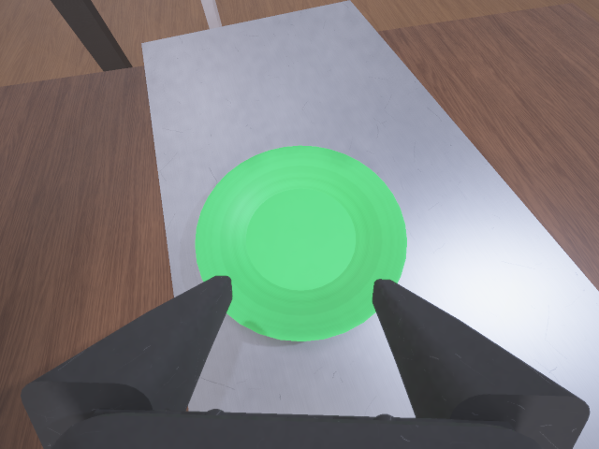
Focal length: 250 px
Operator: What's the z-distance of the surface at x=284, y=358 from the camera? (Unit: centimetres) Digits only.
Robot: 19.5
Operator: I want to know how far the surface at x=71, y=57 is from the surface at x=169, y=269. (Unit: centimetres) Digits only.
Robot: 235.9
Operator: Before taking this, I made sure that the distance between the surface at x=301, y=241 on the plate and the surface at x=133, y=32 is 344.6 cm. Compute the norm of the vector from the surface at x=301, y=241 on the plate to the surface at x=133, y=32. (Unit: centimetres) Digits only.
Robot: 344.6
